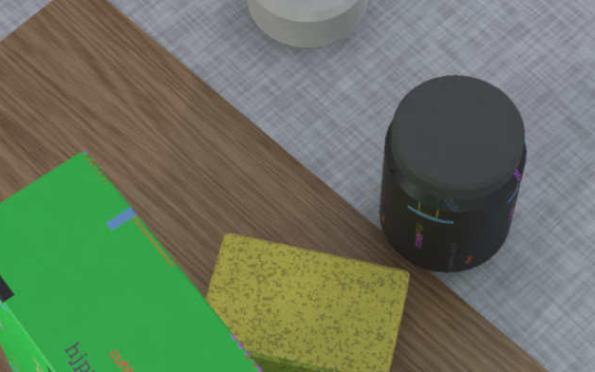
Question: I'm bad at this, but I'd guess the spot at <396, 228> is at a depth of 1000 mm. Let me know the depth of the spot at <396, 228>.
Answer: Around 848 mm.

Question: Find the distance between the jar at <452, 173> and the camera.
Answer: Around 787 mm.

